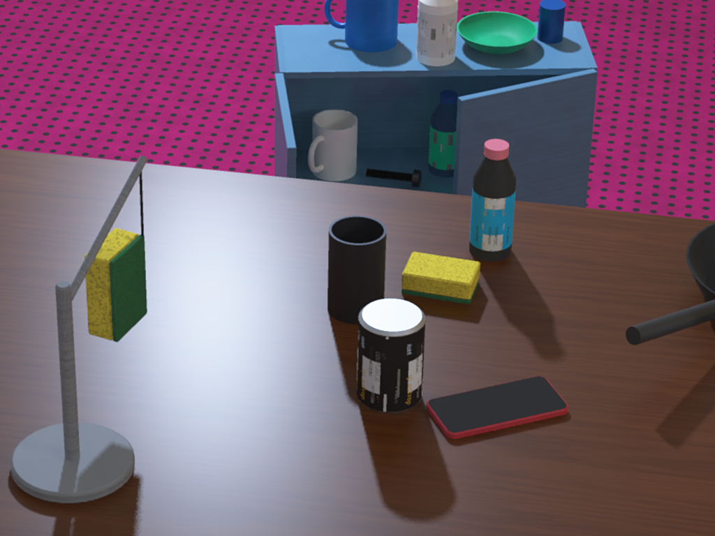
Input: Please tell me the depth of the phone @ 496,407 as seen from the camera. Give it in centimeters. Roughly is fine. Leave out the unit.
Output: 251
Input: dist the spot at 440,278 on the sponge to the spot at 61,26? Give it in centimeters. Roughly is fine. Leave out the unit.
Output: 296
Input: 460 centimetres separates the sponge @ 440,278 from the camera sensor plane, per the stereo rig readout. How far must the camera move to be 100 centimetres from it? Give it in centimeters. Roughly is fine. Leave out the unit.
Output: 360
